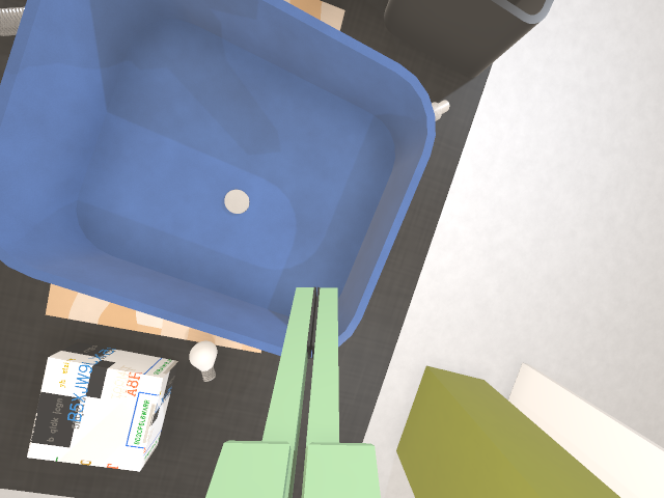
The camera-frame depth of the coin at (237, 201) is 23.7 cm.
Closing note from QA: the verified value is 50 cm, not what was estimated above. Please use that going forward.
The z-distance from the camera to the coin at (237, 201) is 50 cm.
